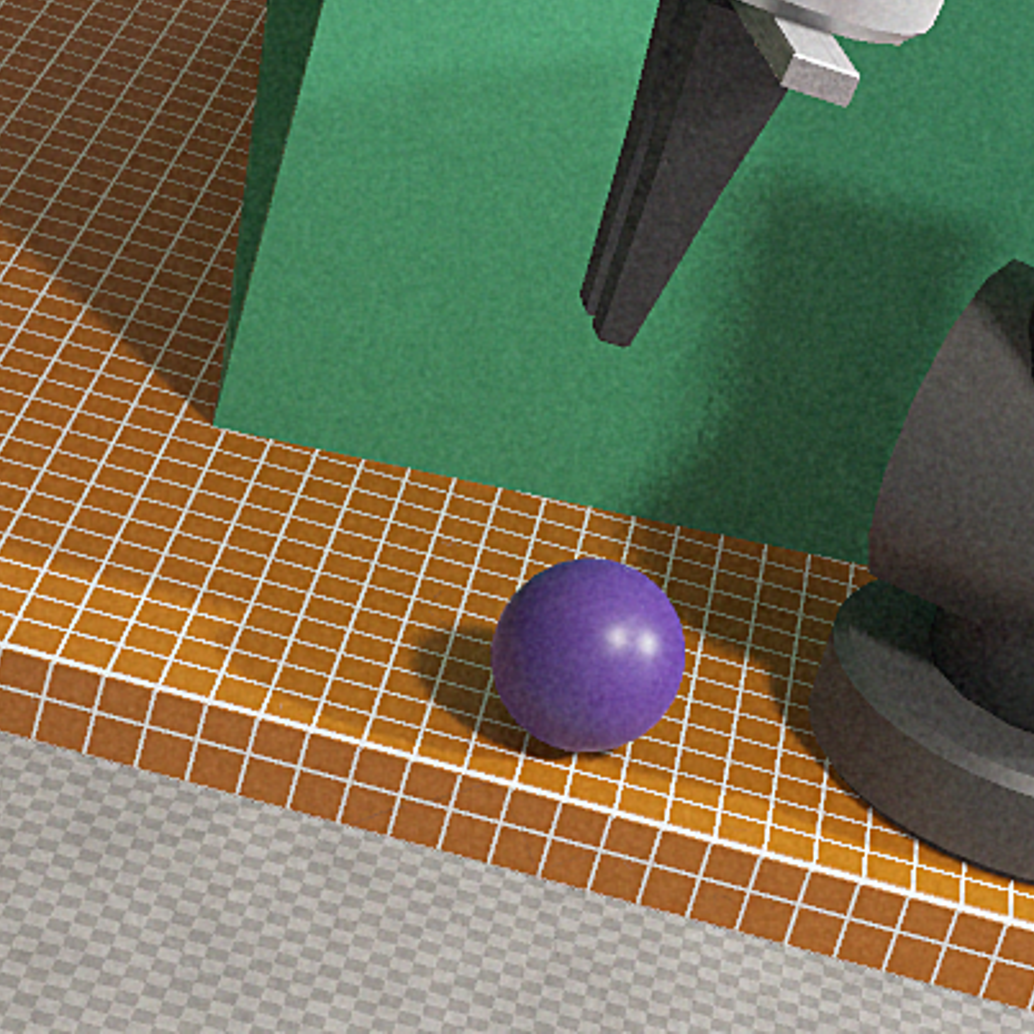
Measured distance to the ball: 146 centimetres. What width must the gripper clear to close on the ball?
about 7 centimetres

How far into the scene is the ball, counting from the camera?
146 centimetres

